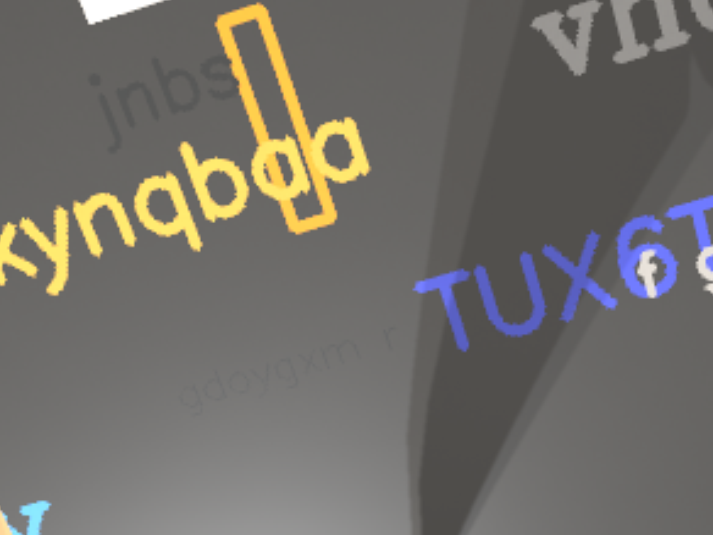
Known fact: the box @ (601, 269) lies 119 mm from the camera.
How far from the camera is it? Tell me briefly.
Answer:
119 mm from the camera.
